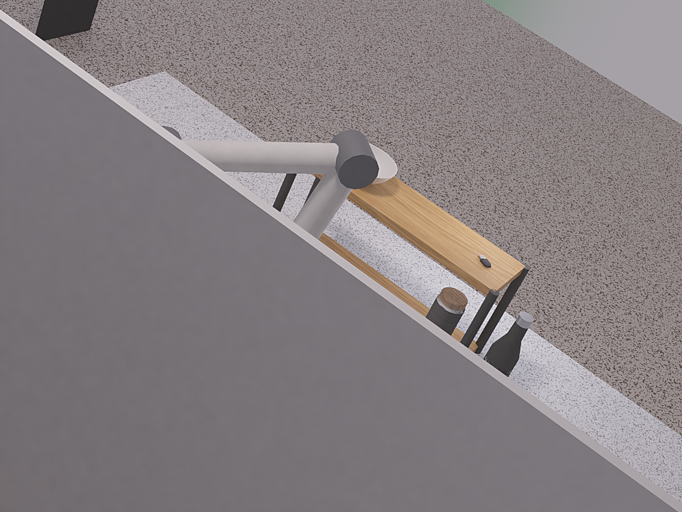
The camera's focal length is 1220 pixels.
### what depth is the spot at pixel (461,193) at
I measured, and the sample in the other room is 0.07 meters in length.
4.88 meters.

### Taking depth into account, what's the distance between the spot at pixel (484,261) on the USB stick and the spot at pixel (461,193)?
2.48 meters.

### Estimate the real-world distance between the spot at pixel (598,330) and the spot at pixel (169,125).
2.15 meters.

